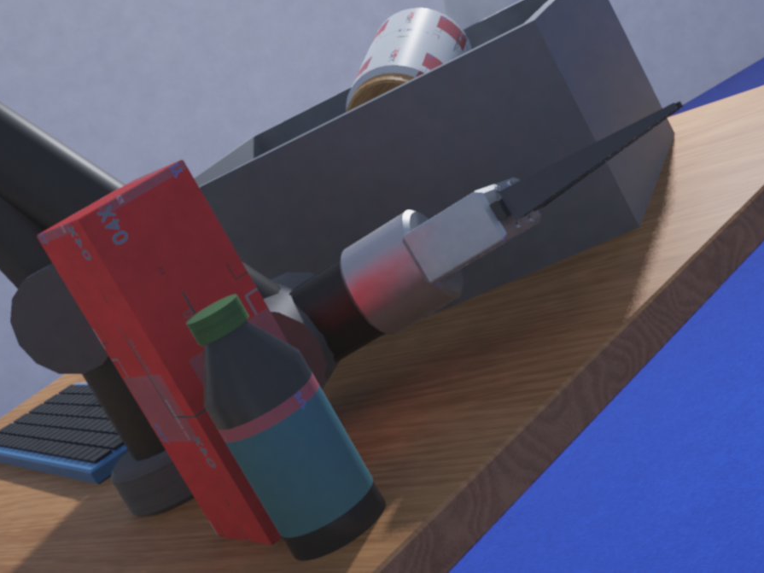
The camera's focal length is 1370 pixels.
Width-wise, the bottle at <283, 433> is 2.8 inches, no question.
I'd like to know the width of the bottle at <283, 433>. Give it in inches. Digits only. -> 2.8
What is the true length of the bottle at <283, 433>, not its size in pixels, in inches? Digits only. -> 7.2
